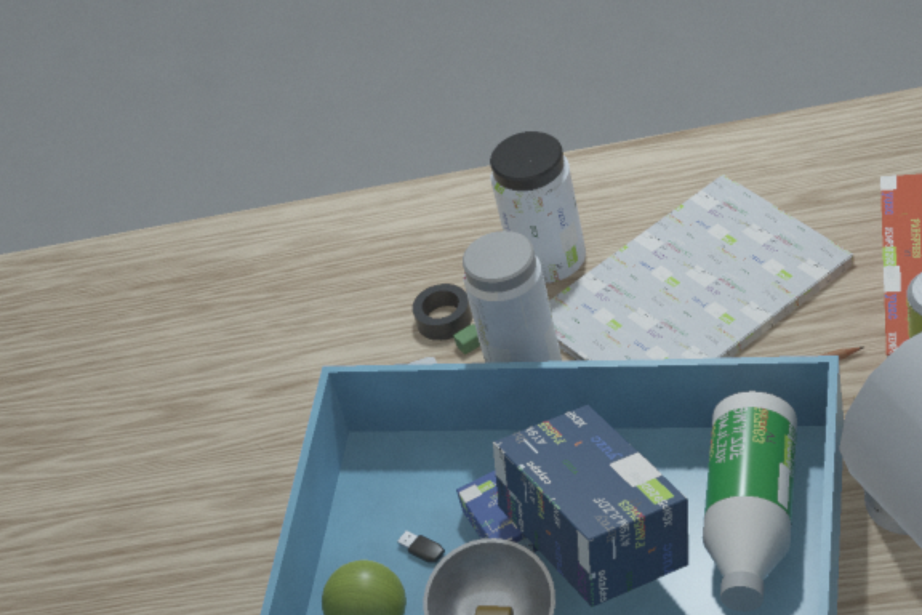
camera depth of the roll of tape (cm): 182
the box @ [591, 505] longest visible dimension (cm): 15
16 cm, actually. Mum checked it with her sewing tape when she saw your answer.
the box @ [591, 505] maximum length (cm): 16
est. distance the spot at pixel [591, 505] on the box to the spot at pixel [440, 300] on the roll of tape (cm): 40
